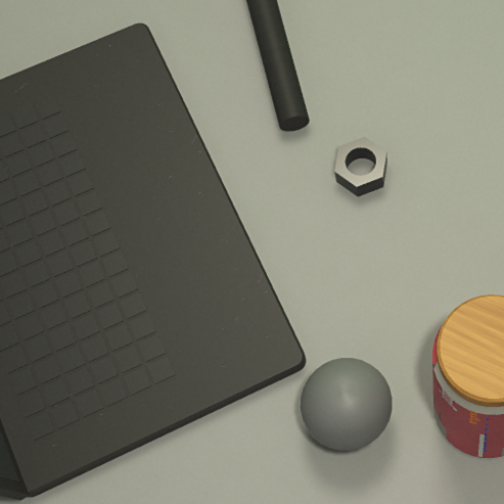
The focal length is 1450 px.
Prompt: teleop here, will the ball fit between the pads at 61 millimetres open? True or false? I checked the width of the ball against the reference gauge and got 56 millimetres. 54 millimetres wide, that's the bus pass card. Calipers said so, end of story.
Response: True.

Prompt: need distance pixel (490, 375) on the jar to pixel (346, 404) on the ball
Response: Around 109 millimetres.

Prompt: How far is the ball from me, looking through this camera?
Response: Around 883 millimetres.

